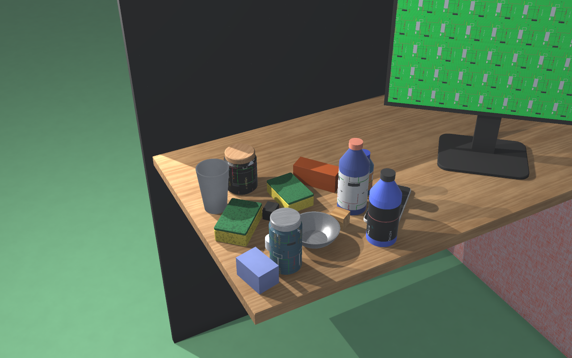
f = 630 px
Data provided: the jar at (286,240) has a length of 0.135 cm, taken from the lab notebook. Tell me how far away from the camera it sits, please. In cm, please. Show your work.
0.135 cm can't be right, so I'll go by the picture.
True span ≈ 13.5 cm
Endpoints: (285, 207), (285, 274)
Span in pixels = 274 - 207 = 67 px
Depth = focal length · true span / span in pixels = 630 · 13.5 / 67 = 126.9 cm
